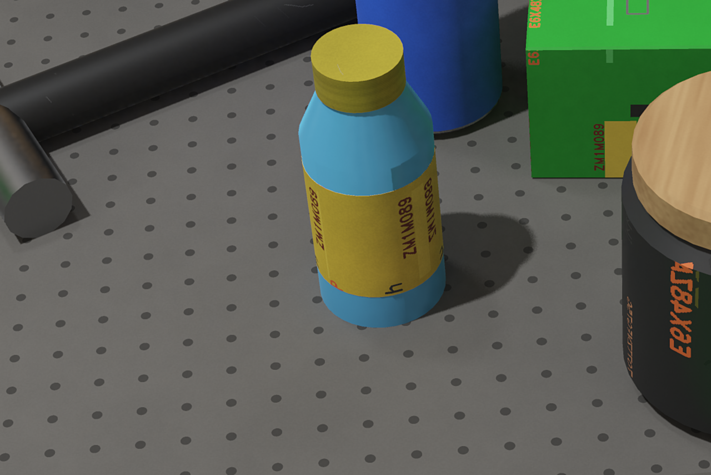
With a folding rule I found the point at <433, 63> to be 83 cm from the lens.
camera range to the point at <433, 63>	83 cm
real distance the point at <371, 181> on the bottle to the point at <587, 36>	11 cm
